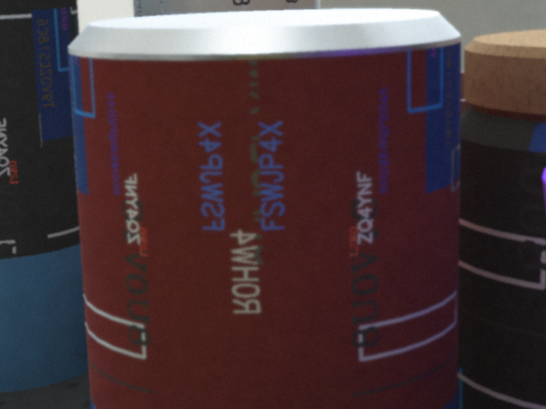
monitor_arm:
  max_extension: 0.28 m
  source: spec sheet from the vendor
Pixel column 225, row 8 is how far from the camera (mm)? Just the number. 384
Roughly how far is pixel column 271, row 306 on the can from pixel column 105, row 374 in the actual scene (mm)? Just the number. 40
